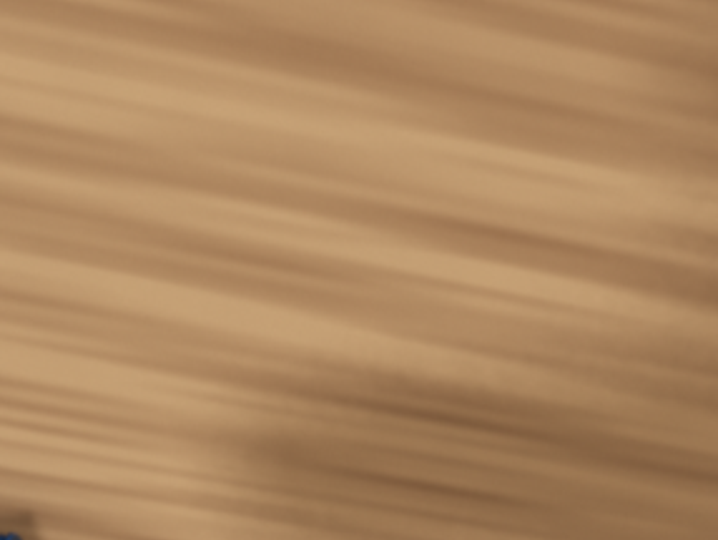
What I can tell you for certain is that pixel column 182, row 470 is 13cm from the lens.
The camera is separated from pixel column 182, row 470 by 13cm.
